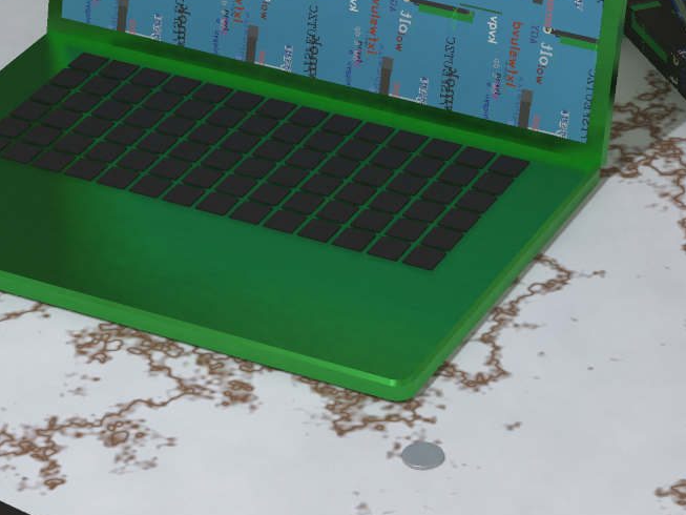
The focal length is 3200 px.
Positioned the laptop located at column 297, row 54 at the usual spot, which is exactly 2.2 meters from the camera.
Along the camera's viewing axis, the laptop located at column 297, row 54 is 2.2 meters out.
